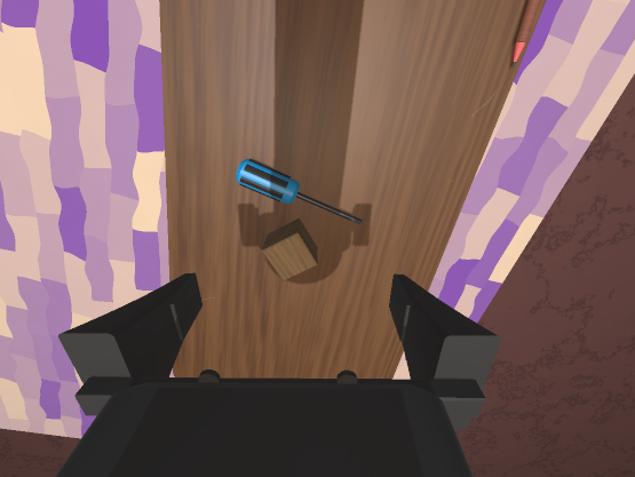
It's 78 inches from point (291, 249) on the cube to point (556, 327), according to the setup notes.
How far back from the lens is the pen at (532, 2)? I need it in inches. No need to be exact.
around 8 inches

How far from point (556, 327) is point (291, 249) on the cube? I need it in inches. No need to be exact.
78 inches

